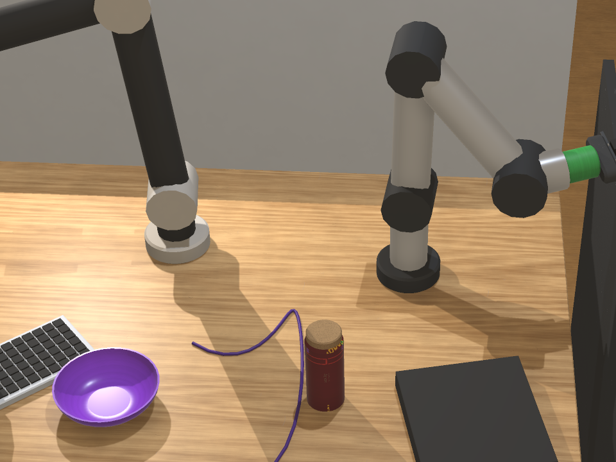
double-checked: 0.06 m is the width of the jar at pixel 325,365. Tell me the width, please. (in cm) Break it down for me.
Physical span = 6.0 cm, as given
Answer: 6.0 cm
